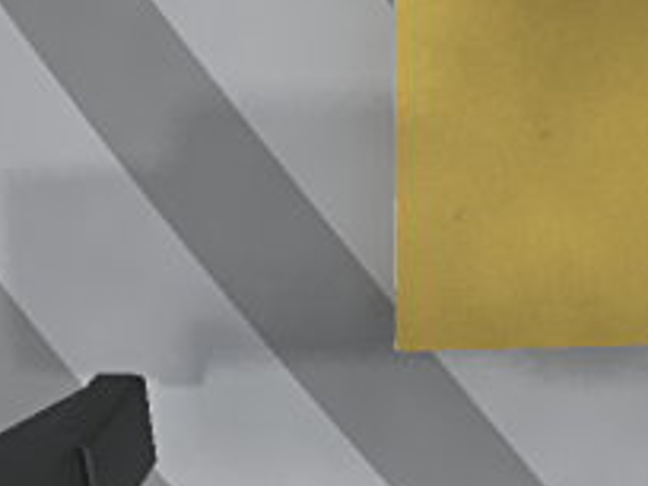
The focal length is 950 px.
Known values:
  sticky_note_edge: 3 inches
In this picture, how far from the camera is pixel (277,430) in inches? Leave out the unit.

6.2

